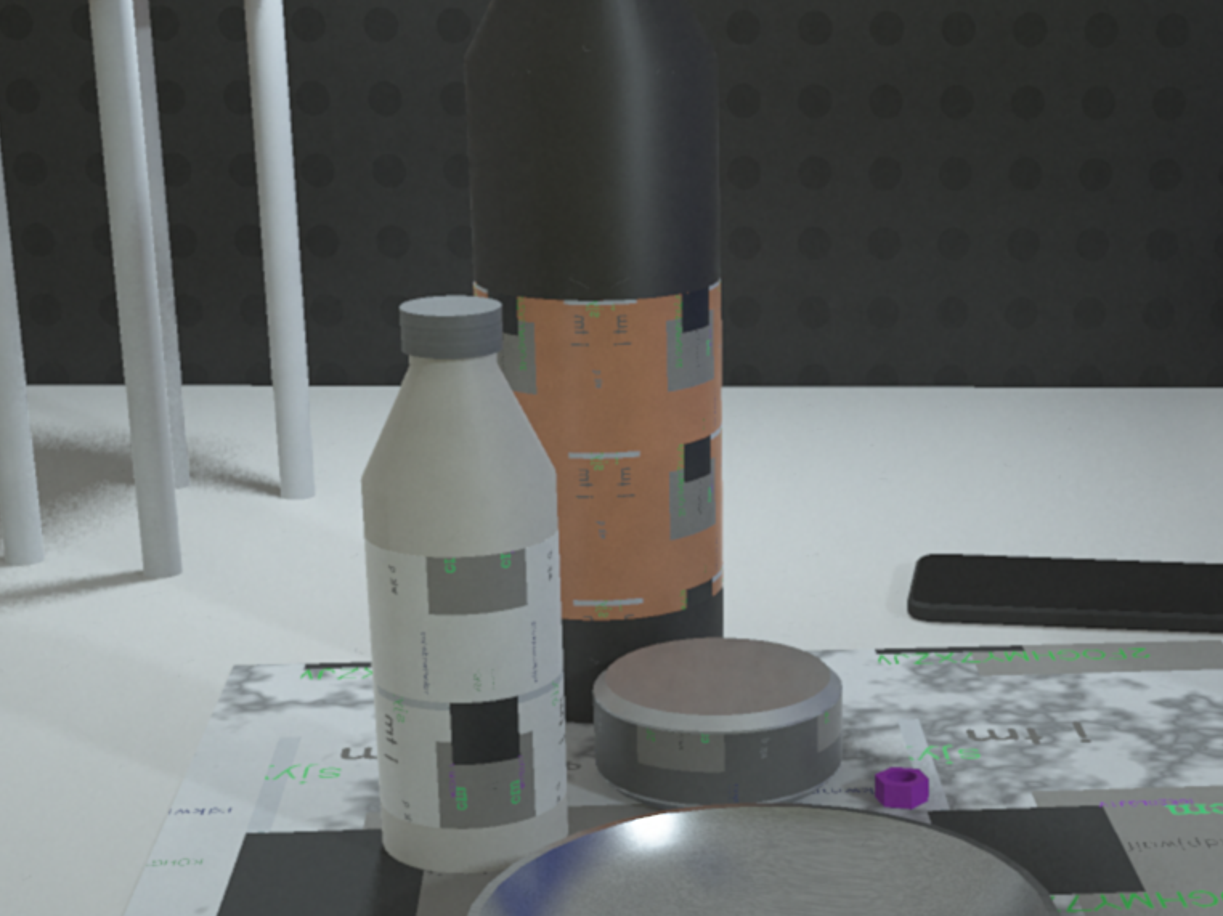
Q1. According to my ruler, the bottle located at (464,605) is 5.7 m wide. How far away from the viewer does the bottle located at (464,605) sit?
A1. 70 centimeters

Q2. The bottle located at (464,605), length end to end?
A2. 17.7 centimeters

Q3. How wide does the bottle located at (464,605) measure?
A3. It looks closer to 5.7 centimeters, so I'd double-check that 5.7 m.

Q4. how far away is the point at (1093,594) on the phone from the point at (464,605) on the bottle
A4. 34.9 centimeters

